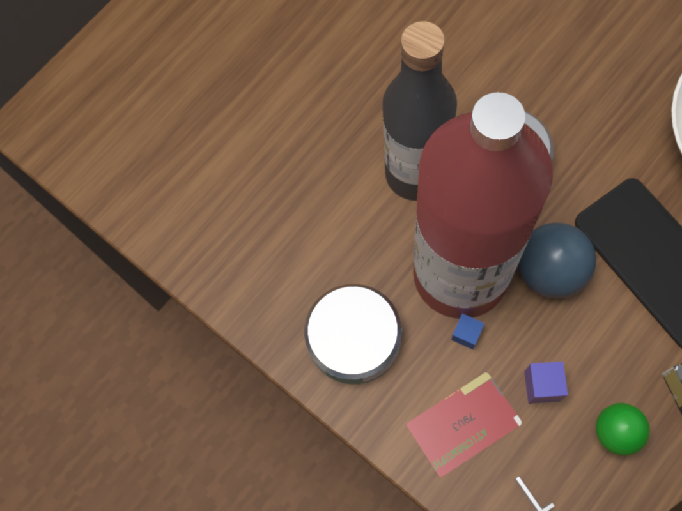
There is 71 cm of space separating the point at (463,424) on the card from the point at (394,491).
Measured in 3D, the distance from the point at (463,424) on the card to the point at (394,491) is 71 cm.
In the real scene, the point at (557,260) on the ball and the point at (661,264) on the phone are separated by 12 cm, point to point.
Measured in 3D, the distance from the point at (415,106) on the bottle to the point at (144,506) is 101 cm.
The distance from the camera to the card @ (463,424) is 74 cm.
